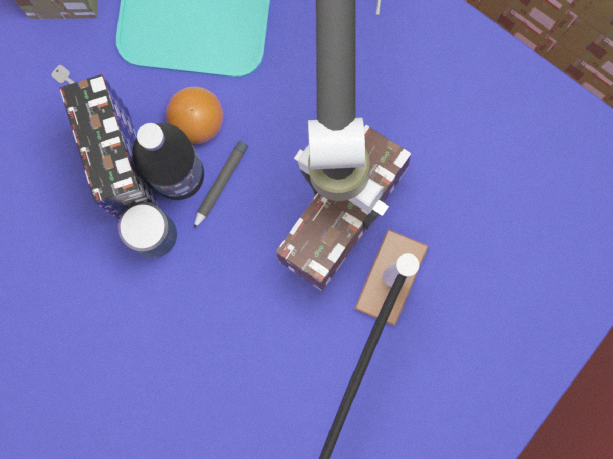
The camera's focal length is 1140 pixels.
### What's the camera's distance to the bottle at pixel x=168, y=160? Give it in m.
about 1.4 metres

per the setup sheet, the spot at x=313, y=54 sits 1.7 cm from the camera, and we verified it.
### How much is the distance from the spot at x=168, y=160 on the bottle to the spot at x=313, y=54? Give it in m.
about 0.3 metres

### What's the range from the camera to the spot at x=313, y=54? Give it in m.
1.7 cm can't be right. It looks like about 1.7 metres.

